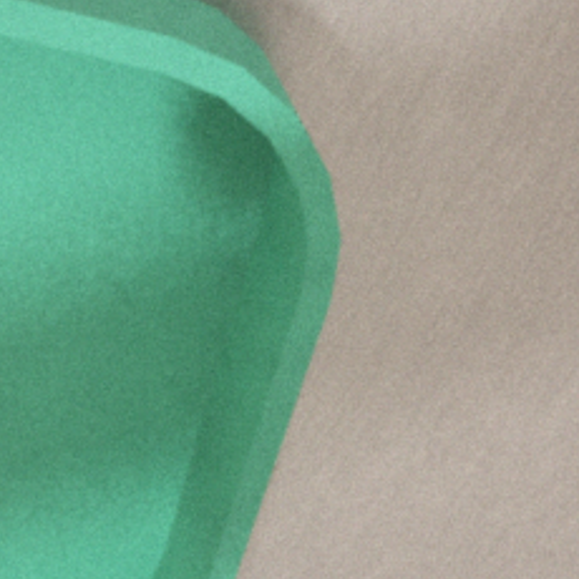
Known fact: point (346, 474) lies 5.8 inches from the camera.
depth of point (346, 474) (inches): 5.8
